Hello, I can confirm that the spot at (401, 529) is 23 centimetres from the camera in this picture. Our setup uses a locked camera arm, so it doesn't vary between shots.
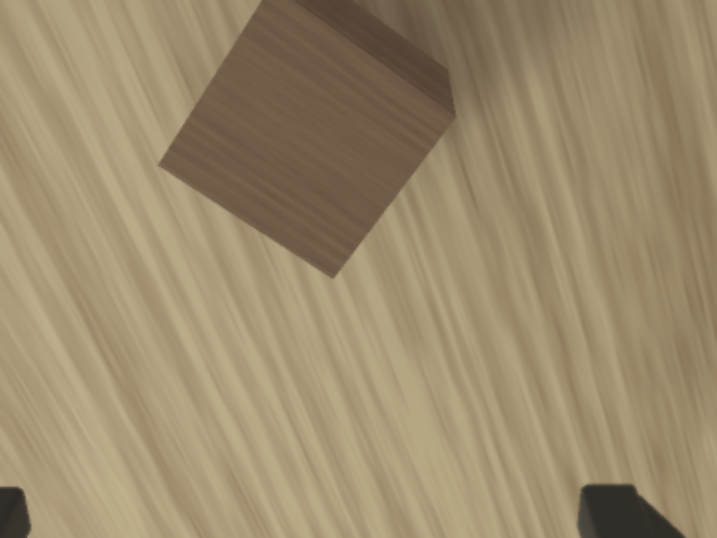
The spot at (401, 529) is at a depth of 23 centimetres.
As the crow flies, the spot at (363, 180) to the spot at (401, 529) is 11 centimetres.
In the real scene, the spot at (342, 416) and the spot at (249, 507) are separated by 3 centimetres, point to point.
